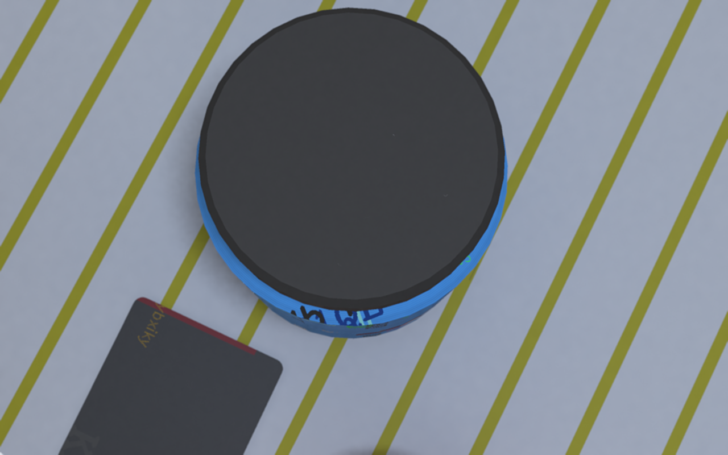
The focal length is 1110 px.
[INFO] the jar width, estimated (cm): 8
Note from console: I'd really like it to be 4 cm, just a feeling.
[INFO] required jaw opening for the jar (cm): 8
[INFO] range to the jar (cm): 27
